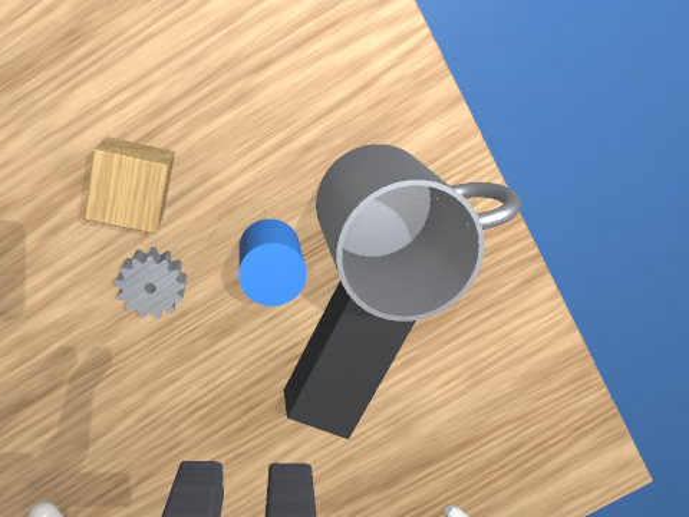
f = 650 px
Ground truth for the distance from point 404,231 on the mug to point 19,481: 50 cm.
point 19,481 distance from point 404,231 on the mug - 50 cm.
